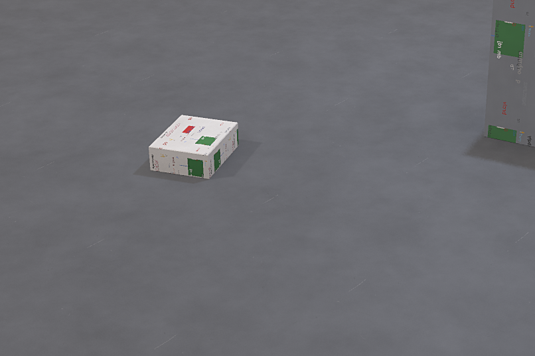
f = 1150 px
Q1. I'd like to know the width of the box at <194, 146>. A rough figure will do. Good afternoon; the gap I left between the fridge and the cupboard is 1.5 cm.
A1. 9 cm

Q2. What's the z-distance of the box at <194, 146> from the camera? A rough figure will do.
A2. 120 cm

